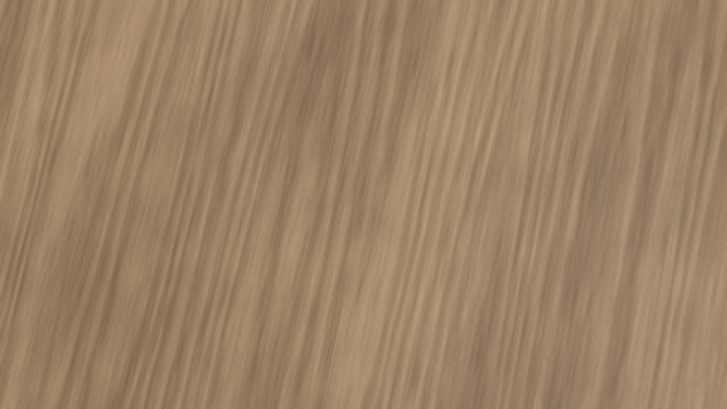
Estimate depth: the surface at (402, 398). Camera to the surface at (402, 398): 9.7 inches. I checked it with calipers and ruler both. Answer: 9.7 inches
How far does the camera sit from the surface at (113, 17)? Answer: 11.2 inches
